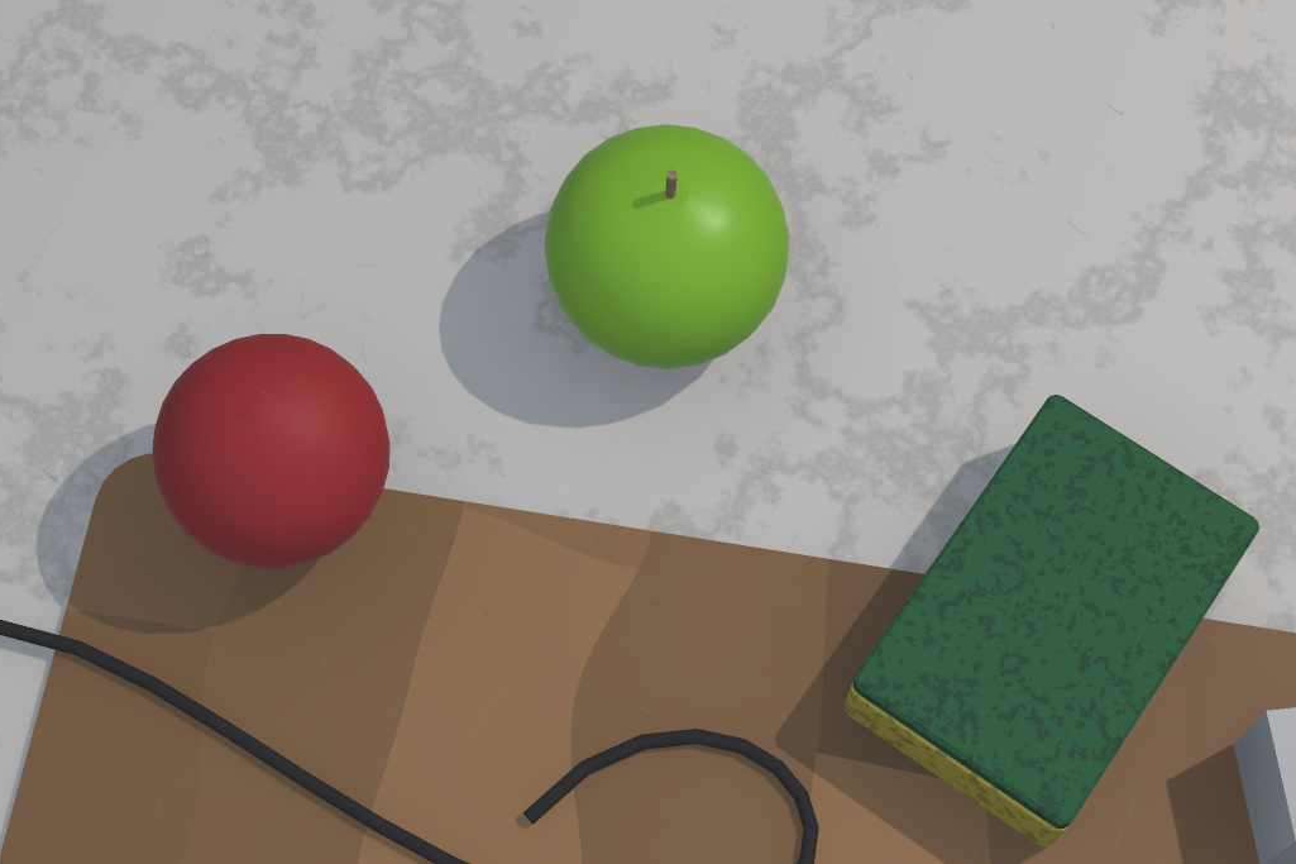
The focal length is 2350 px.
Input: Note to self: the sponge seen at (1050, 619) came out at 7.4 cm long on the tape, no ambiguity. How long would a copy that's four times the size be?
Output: 29.6 cm
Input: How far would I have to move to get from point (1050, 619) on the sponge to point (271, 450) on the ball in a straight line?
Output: 14.7 cm
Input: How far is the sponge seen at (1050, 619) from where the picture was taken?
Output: 43.8 cm
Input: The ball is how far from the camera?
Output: 42.6 cm
